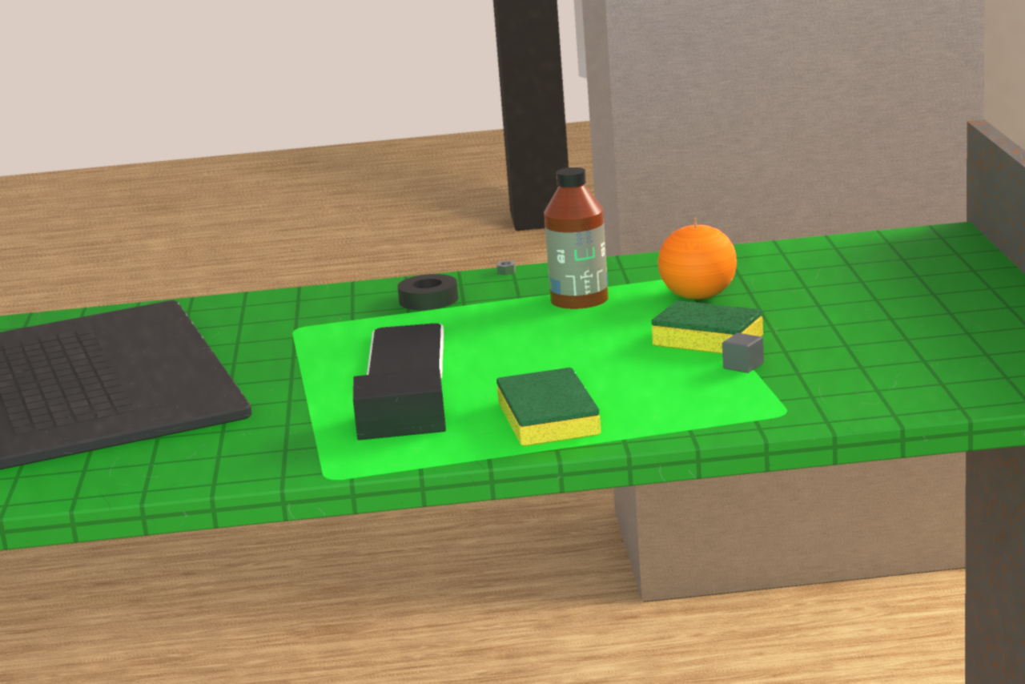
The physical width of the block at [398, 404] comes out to 0.08 m.
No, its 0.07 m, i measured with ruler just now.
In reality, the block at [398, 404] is 0.07 m wide.
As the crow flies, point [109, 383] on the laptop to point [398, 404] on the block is 0.29 m.
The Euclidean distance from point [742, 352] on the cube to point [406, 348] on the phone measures 0.3 m.
